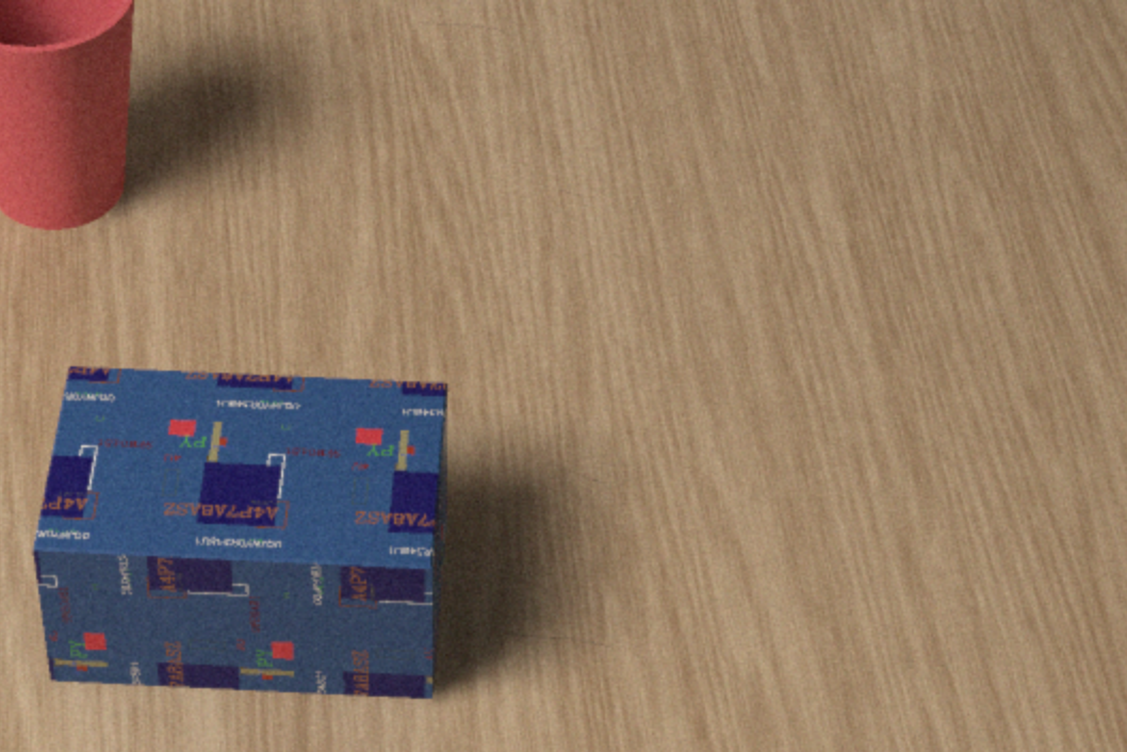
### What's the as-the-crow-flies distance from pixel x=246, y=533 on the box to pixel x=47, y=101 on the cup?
About 20.3 centimeters.

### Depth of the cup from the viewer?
It's about 105.6 centimeters away.

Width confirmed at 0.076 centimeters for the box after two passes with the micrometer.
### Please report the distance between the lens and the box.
Approximately 93.1 centimeters.

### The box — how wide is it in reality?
I think there's been a mix-up: it looks like 11.9 centimeters, not 0.076 centimeters.

